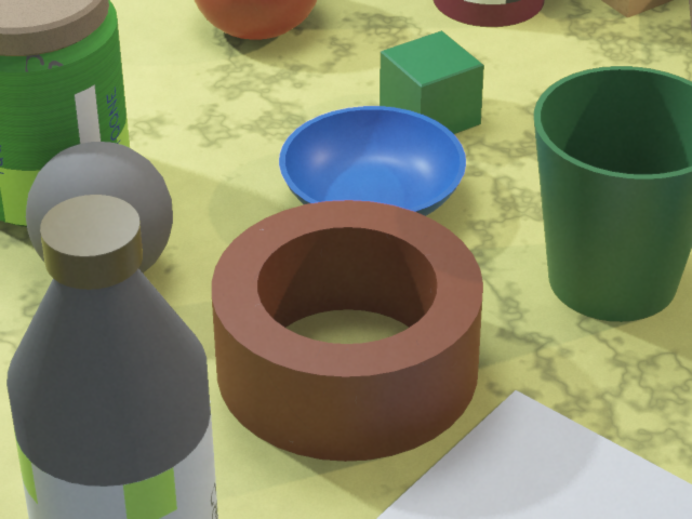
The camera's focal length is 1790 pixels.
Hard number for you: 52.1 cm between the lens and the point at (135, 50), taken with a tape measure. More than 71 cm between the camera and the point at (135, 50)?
Nope.
